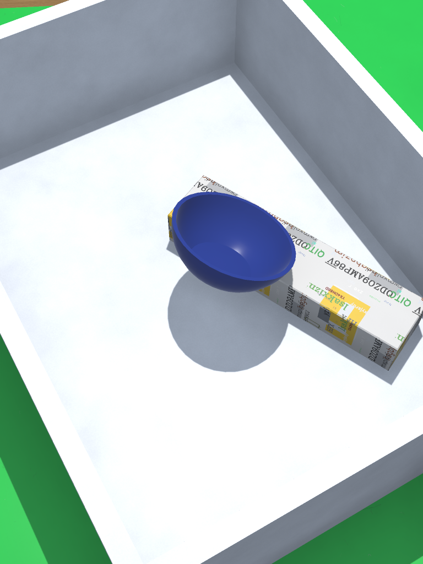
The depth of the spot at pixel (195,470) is 0.544 meters.
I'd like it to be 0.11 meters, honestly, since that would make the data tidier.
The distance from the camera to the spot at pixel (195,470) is 0.544 meters.
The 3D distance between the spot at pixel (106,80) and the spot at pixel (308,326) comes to 0.263 meters.
